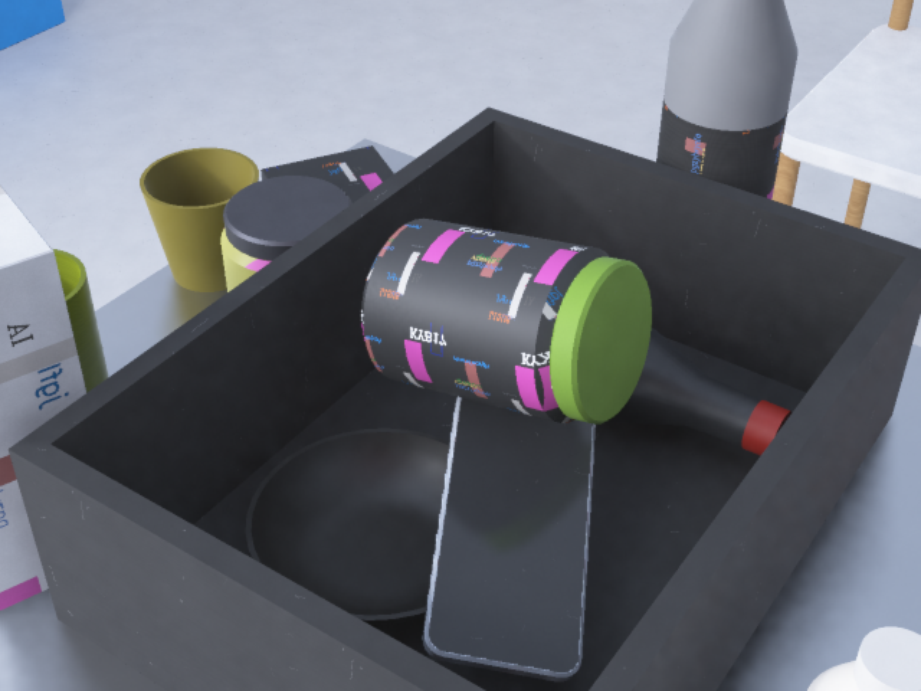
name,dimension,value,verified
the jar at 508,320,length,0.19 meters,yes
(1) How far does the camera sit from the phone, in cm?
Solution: 83.2 centimetres.
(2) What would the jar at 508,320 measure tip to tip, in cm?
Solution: It's 19 centimetres.
